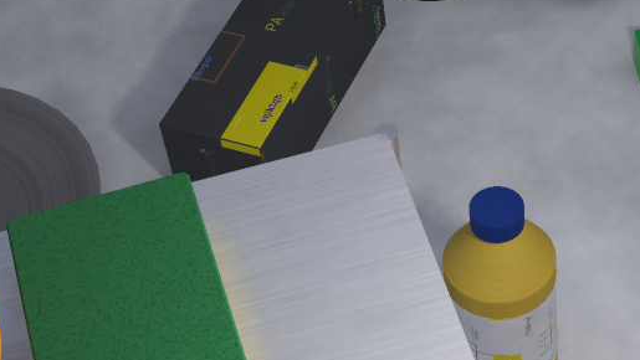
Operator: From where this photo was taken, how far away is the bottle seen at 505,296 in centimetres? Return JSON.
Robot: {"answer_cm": 90}
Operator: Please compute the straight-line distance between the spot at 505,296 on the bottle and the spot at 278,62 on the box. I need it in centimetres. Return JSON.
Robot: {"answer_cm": 28}
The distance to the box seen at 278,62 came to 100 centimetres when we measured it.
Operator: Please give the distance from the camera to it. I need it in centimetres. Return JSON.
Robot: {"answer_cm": 100}
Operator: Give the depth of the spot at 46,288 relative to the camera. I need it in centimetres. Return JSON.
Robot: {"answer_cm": 57}
